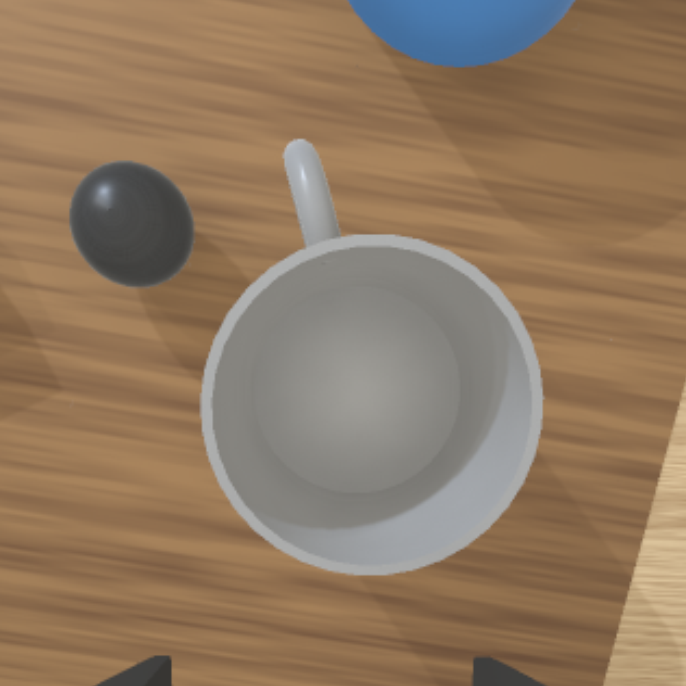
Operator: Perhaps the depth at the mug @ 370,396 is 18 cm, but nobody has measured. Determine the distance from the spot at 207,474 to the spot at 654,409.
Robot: 19.3 cm
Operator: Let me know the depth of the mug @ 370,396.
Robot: 22.8 cm
